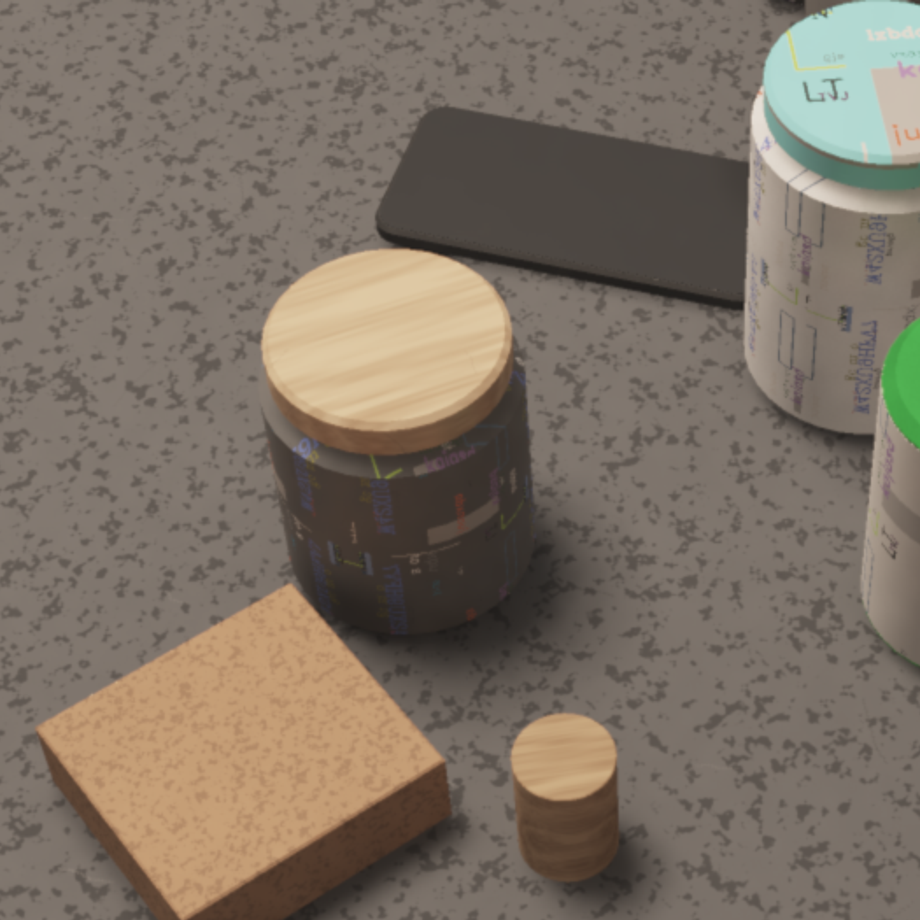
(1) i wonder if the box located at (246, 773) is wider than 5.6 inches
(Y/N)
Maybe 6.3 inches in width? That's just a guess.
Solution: N
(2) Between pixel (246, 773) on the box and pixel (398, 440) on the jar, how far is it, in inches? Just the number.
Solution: 4.4
